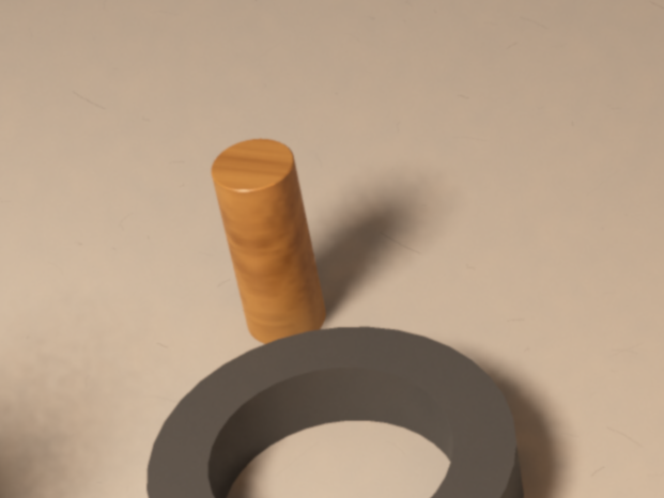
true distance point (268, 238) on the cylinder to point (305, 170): 10.7 cm
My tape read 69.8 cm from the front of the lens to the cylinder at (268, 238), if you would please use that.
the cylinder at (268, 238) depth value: 69.8 cm
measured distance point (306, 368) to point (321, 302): 4.8 cm
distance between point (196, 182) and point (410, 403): 15.7 cm
